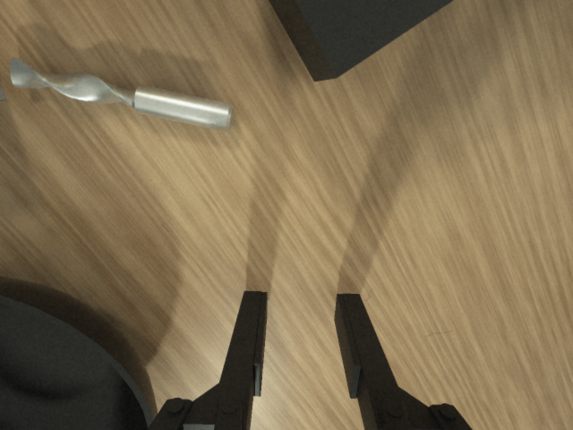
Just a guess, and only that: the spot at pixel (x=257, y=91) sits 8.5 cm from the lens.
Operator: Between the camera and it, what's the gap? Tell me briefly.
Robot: About 12.4 cm.
